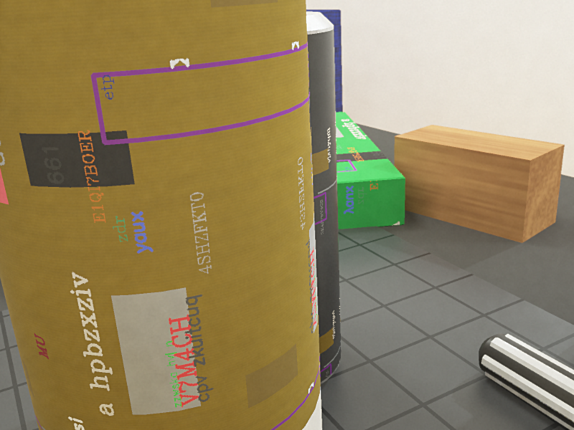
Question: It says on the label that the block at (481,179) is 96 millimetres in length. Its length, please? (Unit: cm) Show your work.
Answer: Real size = 9.6 cm (your figure)
No estimate is needed, so the answer is 9.6 cm.
